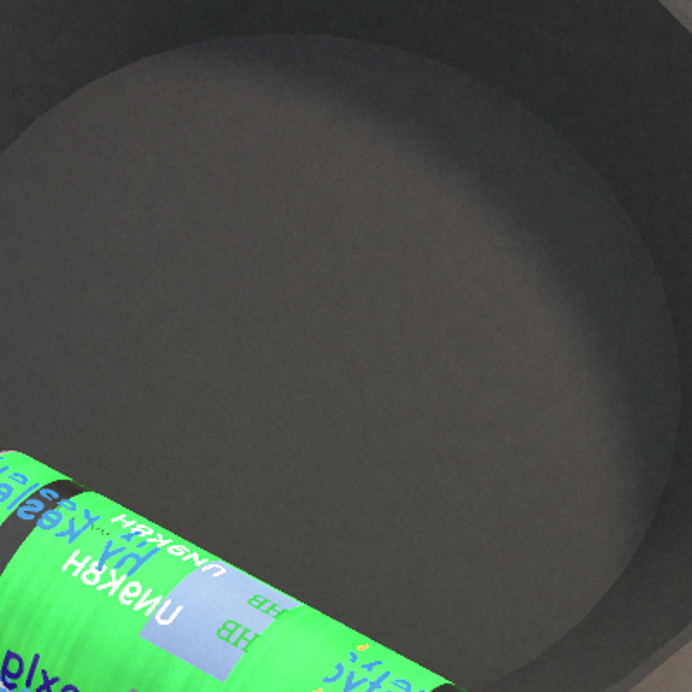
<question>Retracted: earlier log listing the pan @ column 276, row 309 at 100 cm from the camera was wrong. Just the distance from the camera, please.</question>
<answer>Approx. 82.5 cm</answer>
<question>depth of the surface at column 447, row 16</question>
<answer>Approx. 85.2 cm</answer>
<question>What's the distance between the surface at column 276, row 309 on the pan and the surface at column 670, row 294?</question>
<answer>Approx. 9.8 cm</answer>
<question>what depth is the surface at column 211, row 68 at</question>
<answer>Approx. 85.3 cm</answer>
